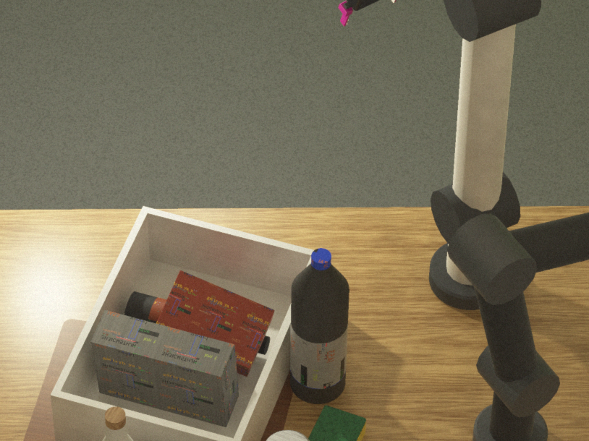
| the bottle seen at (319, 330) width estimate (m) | 0.09 |
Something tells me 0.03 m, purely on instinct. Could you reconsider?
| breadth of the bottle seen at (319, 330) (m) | 0.09 |
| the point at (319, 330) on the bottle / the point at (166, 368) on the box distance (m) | 0.24 |
